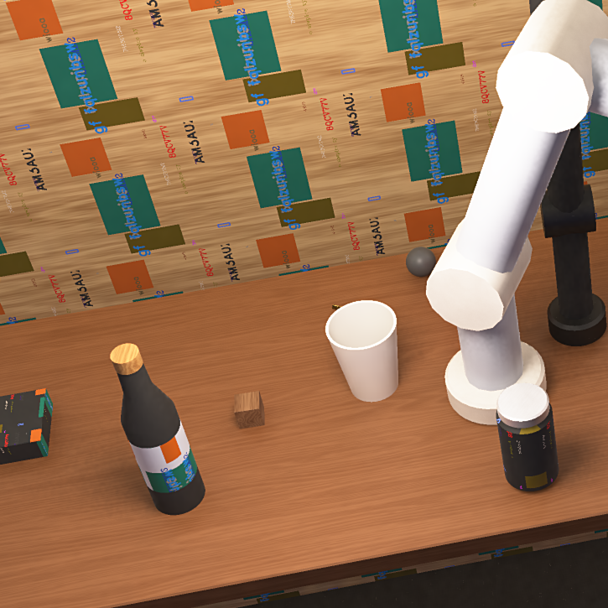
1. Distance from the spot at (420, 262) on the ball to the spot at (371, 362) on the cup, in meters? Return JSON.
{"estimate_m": 0.23}
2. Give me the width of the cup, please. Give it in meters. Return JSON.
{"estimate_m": 0.07}
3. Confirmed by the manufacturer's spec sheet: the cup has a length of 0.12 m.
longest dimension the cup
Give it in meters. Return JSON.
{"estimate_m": 0.12}
